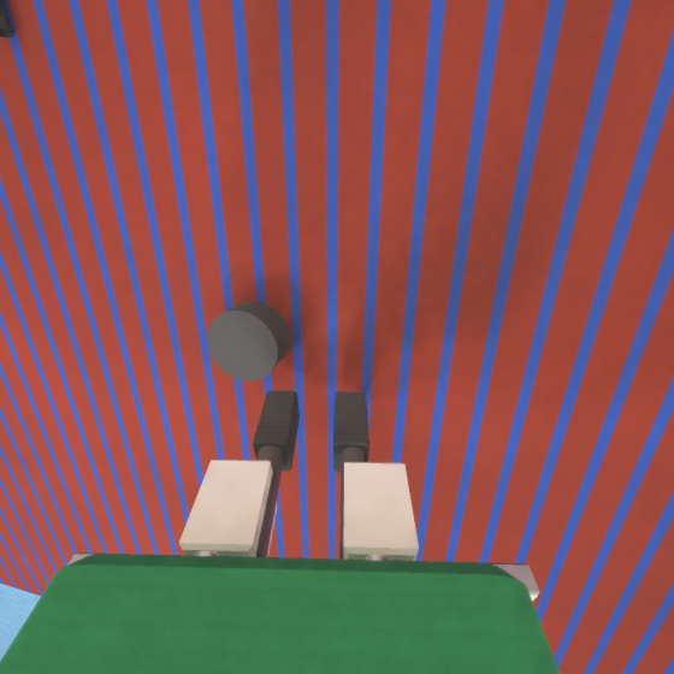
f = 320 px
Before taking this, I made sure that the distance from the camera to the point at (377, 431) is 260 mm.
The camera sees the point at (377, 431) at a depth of 260 mm.
